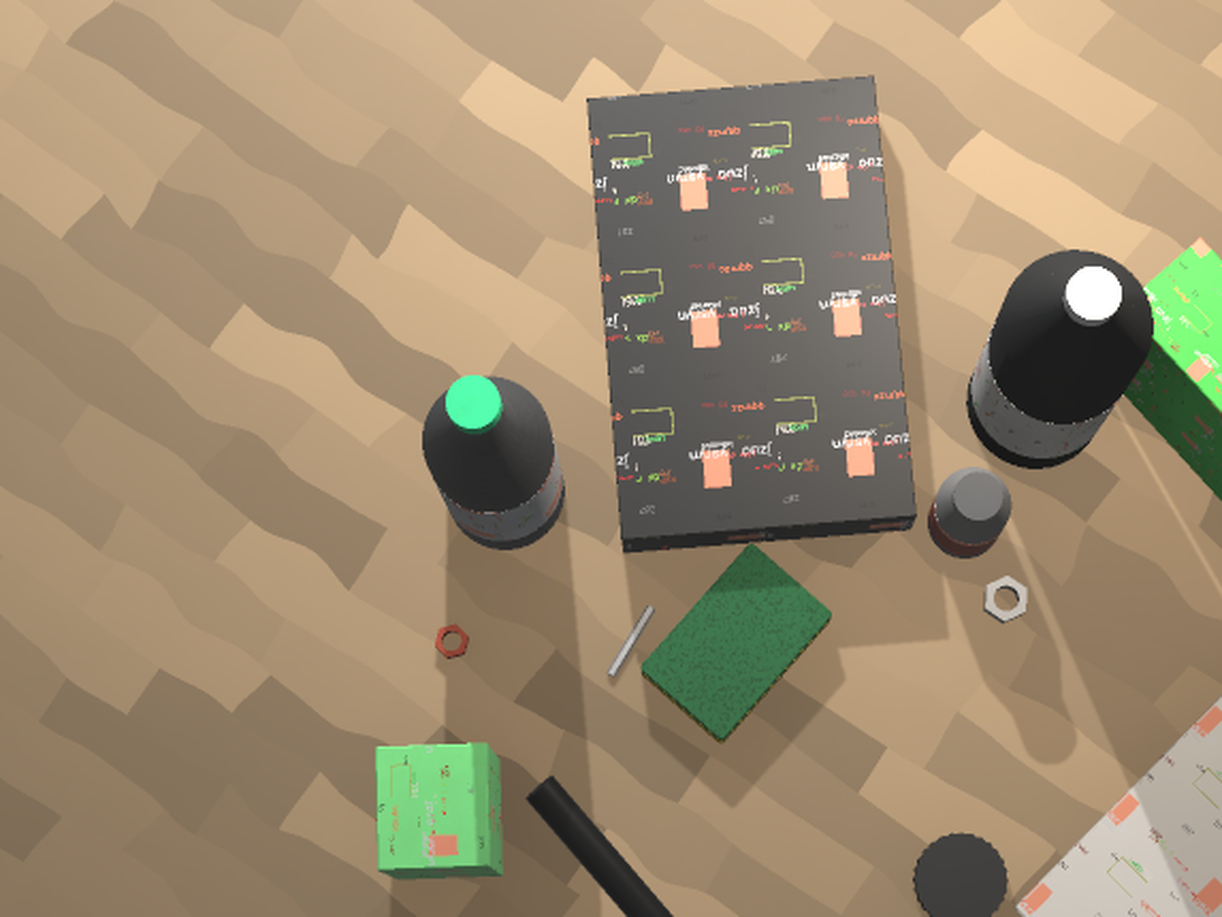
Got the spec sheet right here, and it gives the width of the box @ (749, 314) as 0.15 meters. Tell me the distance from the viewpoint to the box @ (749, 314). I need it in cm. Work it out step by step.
Actual span ≈ 15.0 cm (your figure)
Edge pixels: (604, 326), (895, 302)
Span in the image = √((895 − 604)² + (326 − 302)²) = 292 px
Focal length ≈ 3140 px
Depth = focal length × actual span ÷ span in the image = 3140 × 15.0 ÷ 292 = 161.3 cm
